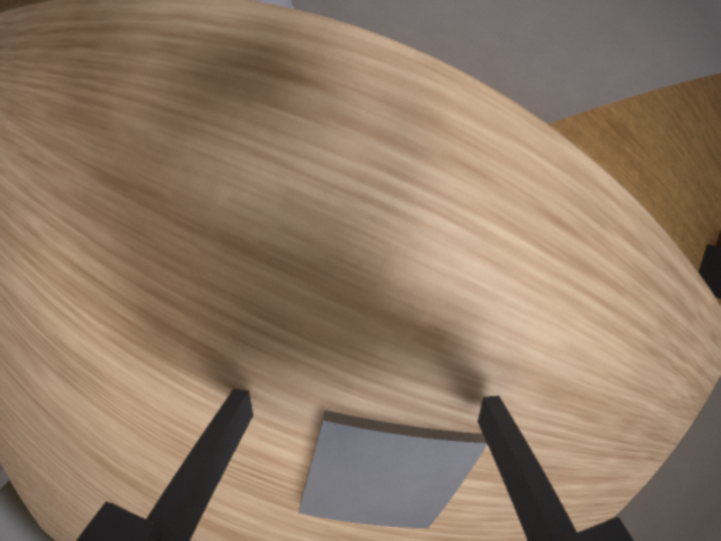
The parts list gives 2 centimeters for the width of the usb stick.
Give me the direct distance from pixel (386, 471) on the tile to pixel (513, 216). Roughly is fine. 12 centimeters
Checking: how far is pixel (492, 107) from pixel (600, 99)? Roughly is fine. 59 centimeters
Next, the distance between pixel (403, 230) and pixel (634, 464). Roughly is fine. 26 centimeters
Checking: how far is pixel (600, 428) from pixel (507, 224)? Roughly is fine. 14 centimeters
